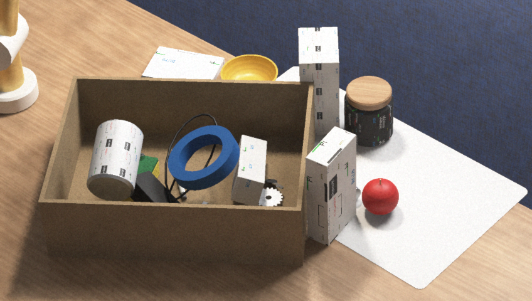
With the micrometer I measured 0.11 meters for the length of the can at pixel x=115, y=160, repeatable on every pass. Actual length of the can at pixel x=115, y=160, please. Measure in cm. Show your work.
True size = 11.0 cm (given)
Answer: 11.0 cm
